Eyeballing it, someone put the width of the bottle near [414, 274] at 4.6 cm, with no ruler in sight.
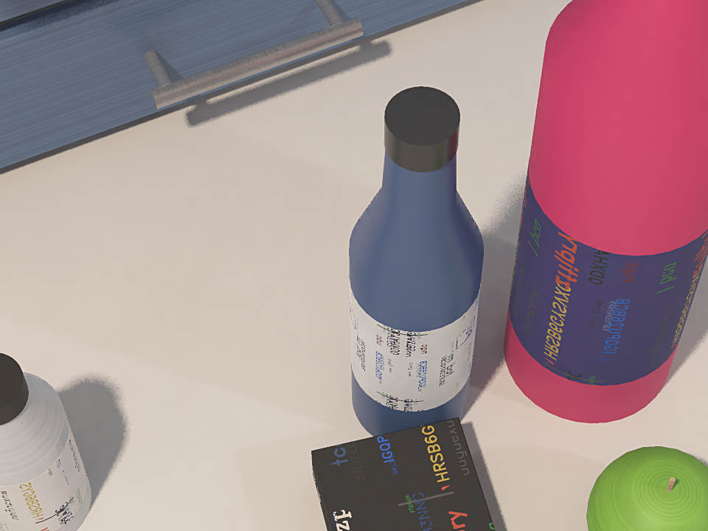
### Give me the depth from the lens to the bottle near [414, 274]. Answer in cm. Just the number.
66.6

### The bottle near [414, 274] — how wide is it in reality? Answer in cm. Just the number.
5.9

